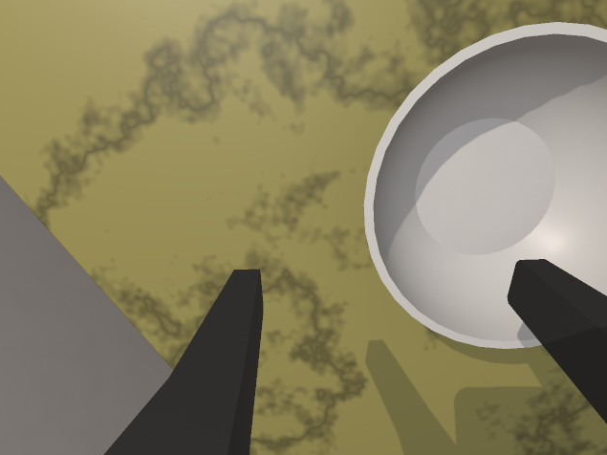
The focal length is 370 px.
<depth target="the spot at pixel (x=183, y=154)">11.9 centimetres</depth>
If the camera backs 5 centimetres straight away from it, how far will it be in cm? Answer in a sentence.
Going by the figure you gave, it's 16.9 centimetres.

